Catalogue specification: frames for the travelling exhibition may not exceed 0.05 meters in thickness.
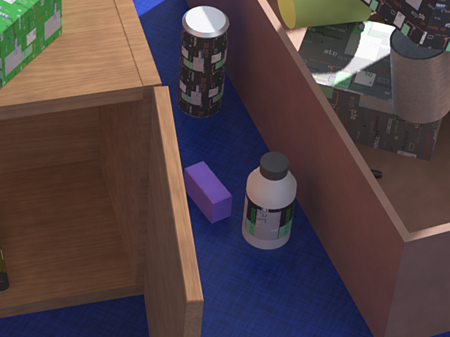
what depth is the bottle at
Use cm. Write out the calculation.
True size ≈ 5.2 cm
Edge pixels: (245, 197), (294, 203)
Apparent size = sqrt((294 - 245)^2 + (203 - 197)^2) = 49 px
Focal length ≈ 1620 px
Distance = focal length * true size / apparent size = 1620 * 5.2 / 49 = 171.9 cm
